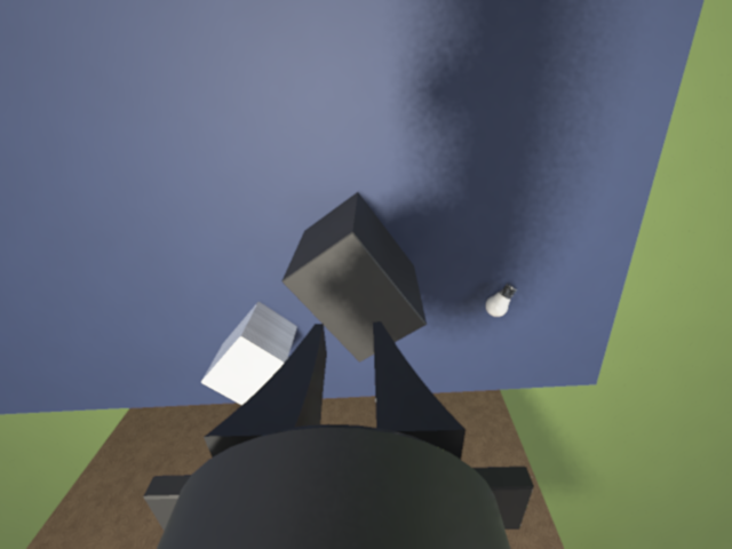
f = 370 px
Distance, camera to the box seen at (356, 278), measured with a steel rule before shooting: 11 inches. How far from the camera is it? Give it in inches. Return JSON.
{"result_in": 11}
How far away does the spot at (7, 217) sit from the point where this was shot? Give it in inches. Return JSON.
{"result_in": 15}
